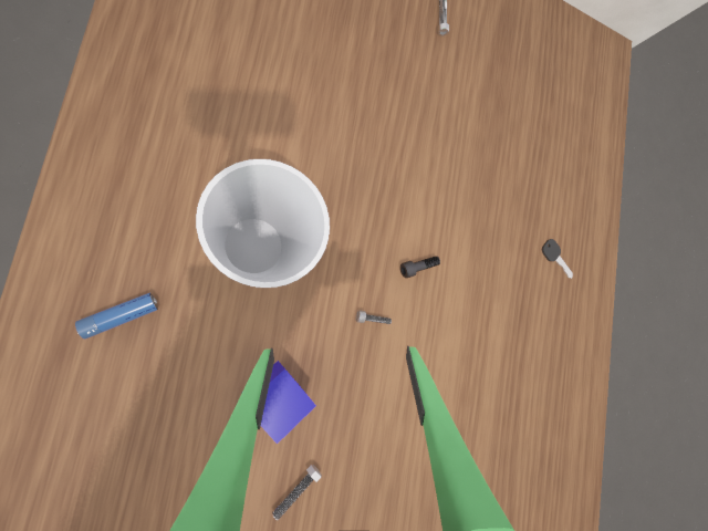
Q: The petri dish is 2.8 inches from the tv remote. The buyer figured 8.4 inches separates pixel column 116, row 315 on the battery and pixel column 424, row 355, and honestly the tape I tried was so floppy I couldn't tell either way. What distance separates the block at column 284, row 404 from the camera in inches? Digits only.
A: 10.5
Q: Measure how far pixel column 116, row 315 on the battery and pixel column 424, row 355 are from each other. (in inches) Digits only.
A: 10.4
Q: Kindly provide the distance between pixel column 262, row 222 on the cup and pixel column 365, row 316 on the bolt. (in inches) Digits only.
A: 4.8
